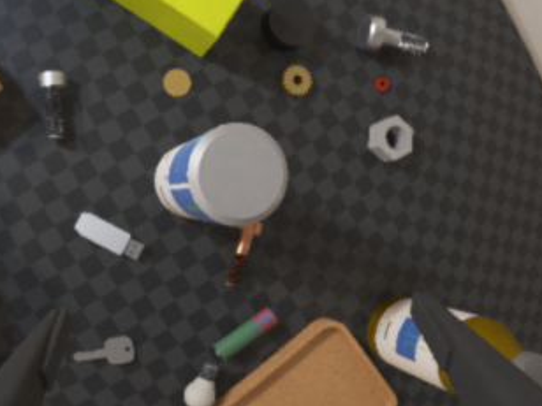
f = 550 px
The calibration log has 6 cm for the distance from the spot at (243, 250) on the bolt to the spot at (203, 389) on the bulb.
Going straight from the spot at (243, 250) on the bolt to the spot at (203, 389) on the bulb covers 6 cm.
